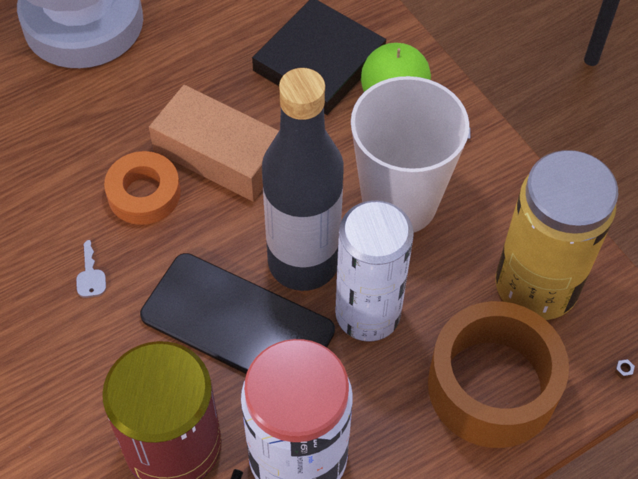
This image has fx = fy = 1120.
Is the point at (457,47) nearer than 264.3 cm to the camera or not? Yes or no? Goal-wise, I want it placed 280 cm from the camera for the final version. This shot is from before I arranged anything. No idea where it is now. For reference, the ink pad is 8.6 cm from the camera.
Yes
